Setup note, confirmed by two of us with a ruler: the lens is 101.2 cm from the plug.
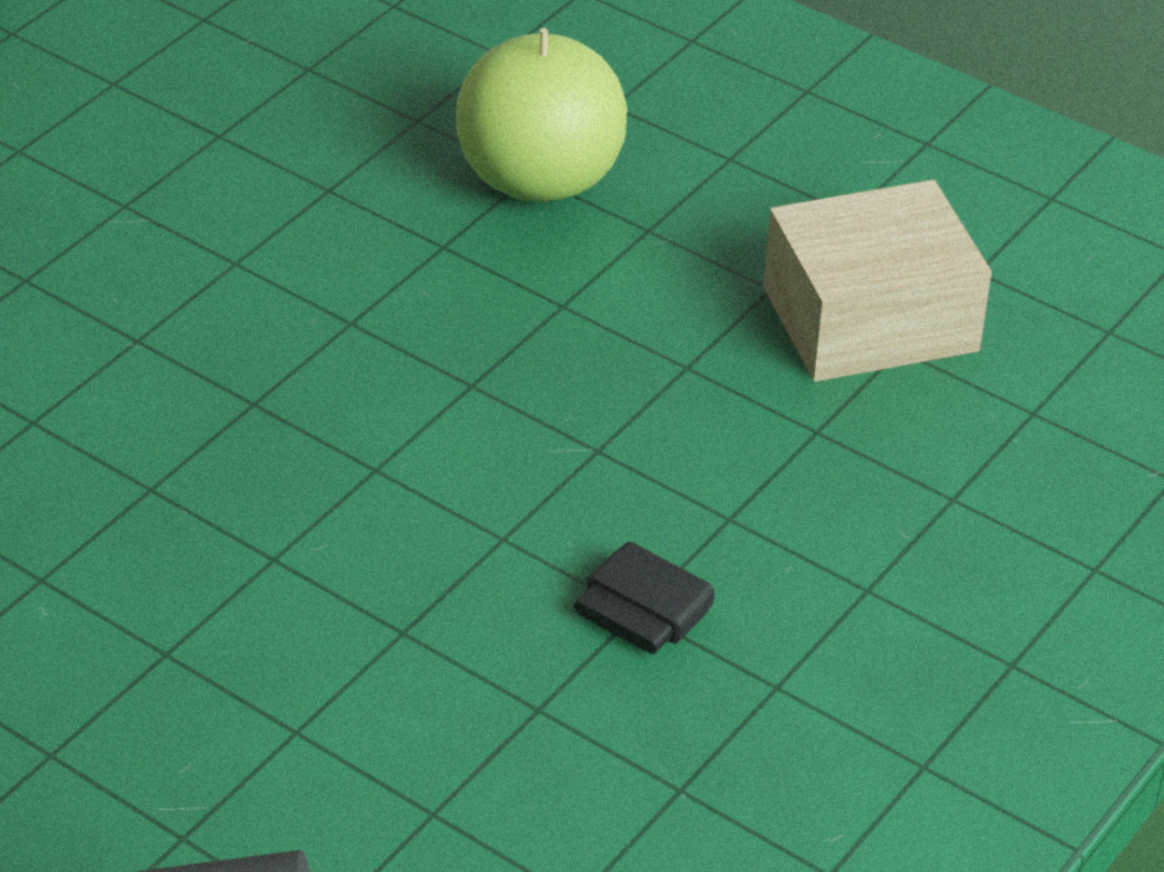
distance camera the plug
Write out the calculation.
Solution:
Depth = 101.2 cm, as given
There's nothing to calculate: the depth is 101.2 cm.
